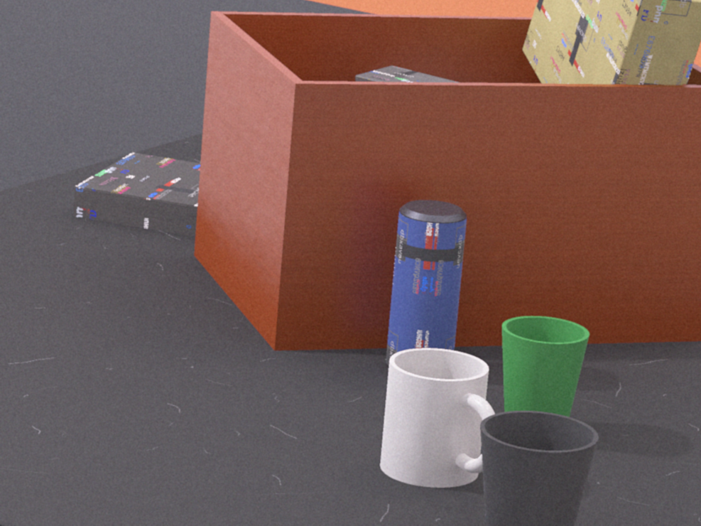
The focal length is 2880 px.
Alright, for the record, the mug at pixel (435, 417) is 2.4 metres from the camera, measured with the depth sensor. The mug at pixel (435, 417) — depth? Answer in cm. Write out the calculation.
Distance from the camera = 240.0 cm (your figure)
So the depth is 240.0 cm.
